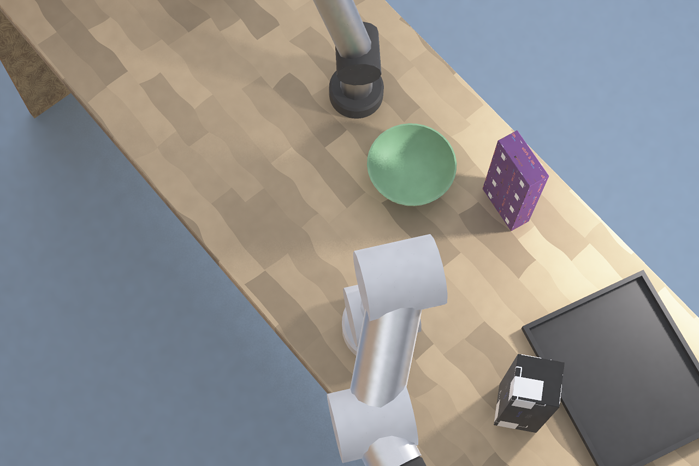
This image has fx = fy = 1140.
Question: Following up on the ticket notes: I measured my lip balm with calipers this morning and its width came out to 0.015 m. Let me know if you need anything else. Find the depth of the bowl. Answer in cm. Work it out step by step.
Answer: Real size ≈ 14.8 cm
Edges: (367, 164), (456, 164)
Size in the image = 456 - 367 = 89 px
Distance from the camera = focal length * real size / size in the image = 1140 * 14.8 / 89 = 189.6 cm
